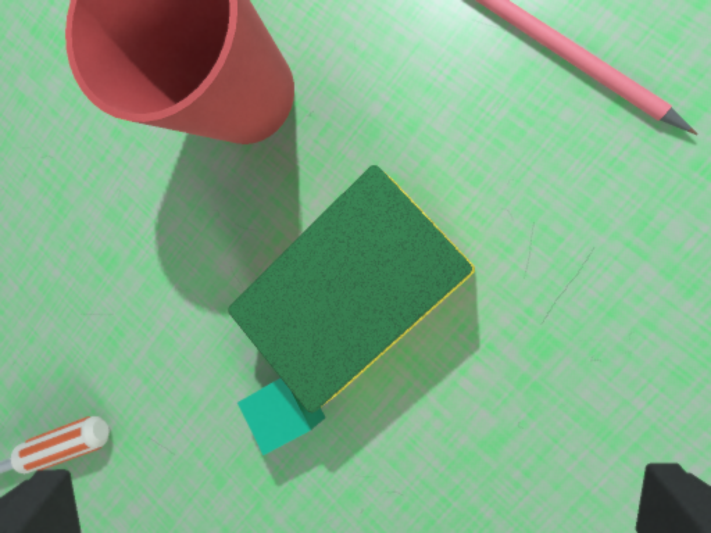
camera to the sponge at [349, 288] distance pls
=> About 21.5cm.
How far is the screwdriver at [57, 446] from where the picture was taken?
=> About 27.6cm.
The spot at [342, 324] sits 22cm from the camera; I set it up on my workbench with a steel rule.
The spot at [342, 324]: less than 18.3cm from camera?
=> No.
